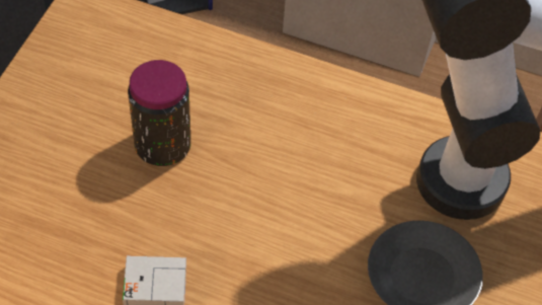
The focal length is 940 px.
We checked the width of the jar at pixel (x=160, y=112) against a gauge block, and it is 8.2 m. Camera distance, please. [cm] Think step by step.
8.2 m can't be right, so I'll go by the picture.
True span ≈ 8.2 cm
Edges: (131, 114), (189, 111)
Span in the image = √((189 - 131)² + (114 - 111)²) = 58 px
Depth = focal length × true span / span in the image = 940 × 8.2 / 58 = 132.9 cm
